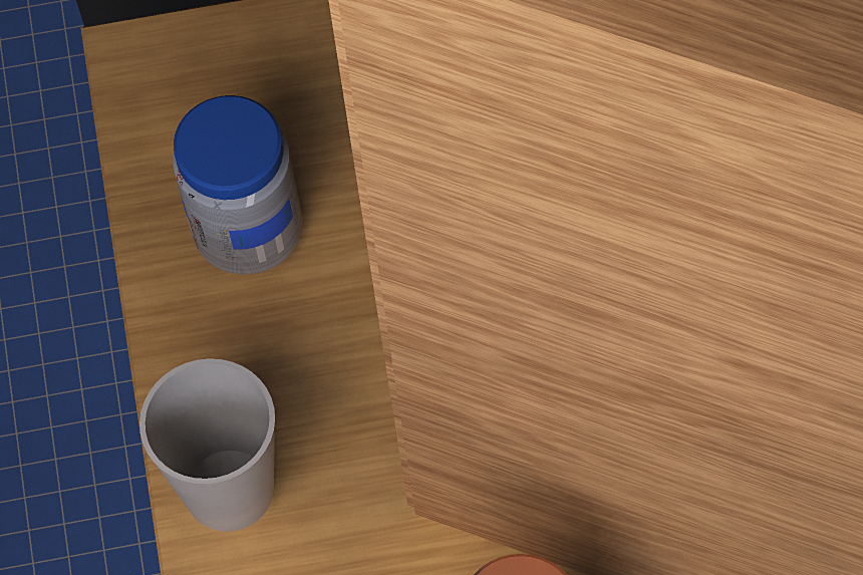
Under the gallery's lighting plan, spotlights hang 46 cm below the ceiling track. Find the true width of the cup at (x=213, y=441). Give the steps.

Distance: about 147.5 cm
Edge pixels: (144, 445), (274, 445)
Apparent size = 274 - 144 = 130 px
Focal length: about 2750 px
True size = distance * apparent size / focal length = 147.5 * 130 / 2750 = 7.0 cm
